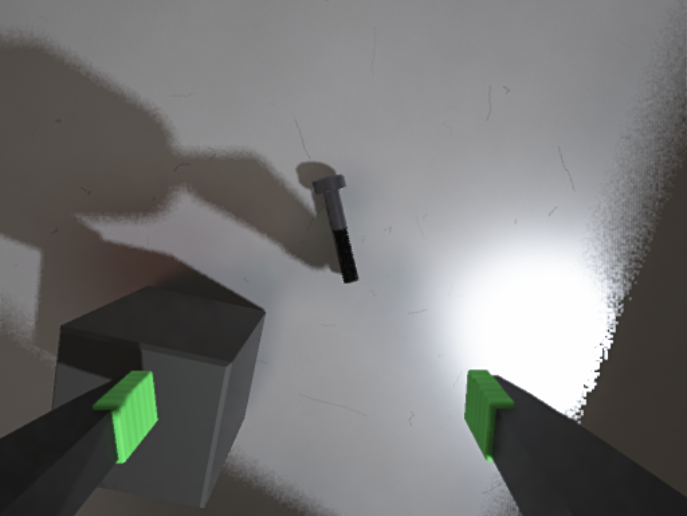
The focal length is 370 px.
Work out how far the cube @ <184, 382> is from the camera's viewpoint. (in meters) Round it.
0.13 m
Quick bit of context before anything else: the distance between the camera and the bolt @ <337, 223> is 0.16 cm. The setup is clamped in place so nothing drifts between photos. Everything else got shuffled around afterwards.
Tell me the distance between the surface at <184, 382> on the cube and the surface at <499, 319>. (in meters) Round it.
0.15 m
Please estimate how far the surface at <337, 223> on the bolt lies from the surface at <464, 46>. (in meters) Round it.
0.1 m
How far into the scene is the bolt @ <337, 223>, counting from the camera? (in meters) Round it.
Roughly 0.16 m. The 0.16 cm figure must have the wrong number or unit.
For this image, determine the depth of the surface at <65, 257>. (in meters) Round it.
0.18 m
